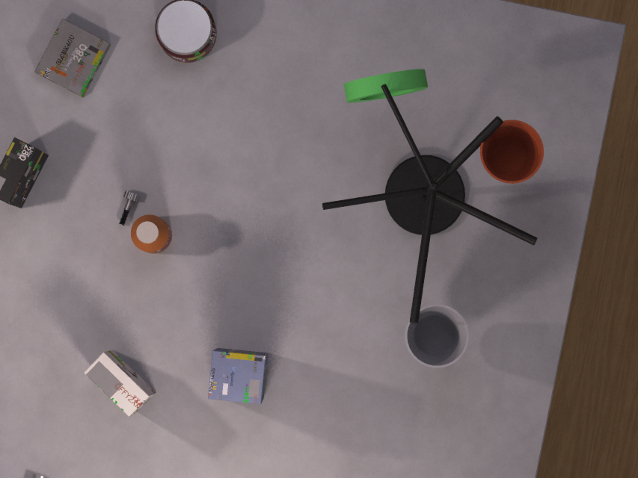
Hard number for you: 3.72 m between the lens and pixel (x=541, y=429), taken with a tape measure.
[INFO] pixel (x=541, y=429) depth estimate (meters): 3.72
